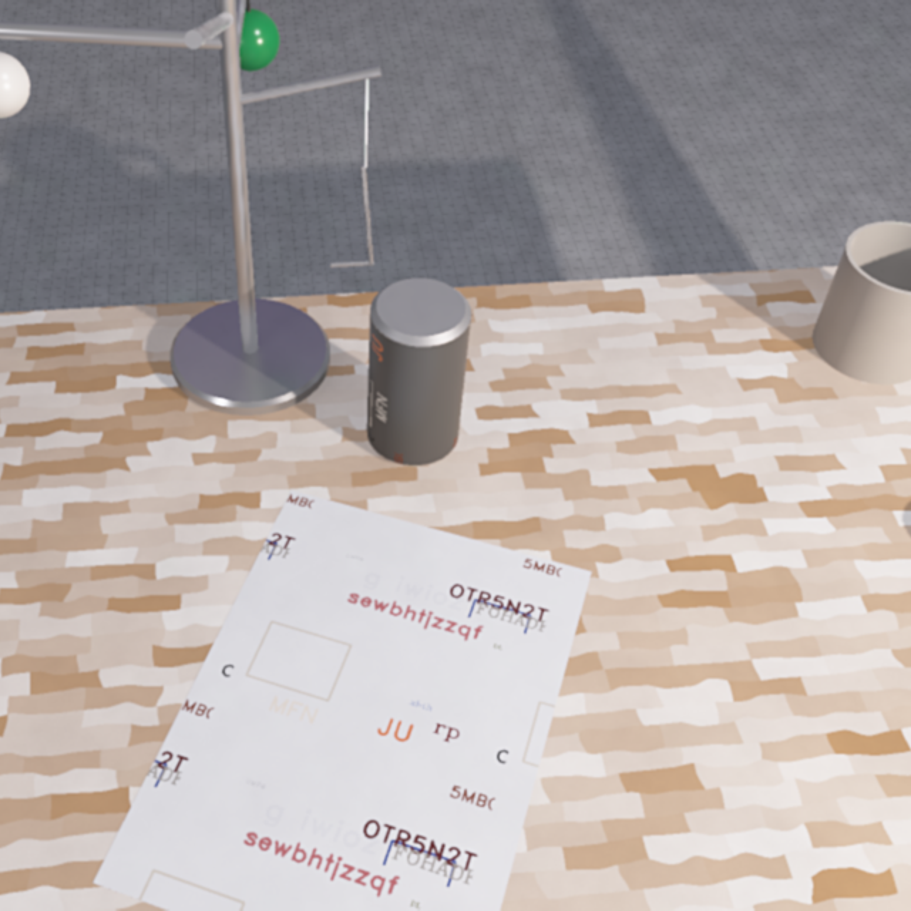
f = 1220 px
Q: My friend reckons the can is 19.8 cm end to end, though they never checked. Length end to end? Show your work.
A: Depth ≈ 82.9 cm
Edges: (411, 466), (422, 278)
Size in the image = √((422 − 411)² + (466 − 278)²) = 188 px
Real size = depth × size in the image / focal length = 82.9 × 188 / 1220 = 12.8 cm
